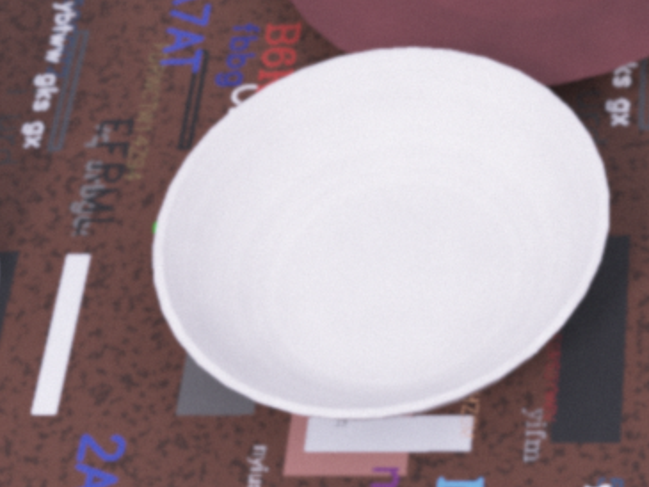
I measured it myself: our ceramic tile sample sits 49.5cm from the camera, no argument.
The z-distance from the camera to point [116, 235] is 84.2cm.
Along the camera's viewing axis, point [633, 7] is 84.5cm out.
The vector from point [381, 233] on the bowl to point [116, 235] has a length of 9.9cm.
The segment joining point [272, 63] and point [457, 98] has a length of 9.2cm.
